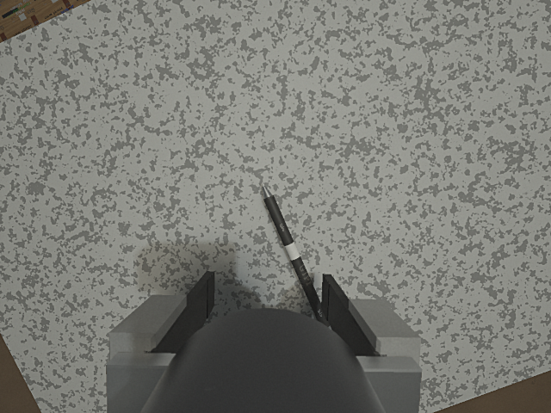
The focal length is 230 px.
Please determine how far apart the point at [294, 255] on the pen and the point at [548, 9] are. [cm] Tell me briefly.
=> I get 23 cm.
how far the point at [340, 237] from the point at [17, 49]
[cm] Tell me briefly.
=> approx 26 cm
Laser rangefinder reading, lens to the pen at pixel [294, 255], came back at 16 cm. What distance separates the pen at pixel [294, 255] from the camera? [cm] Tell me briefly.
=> Depth: 16 cm.
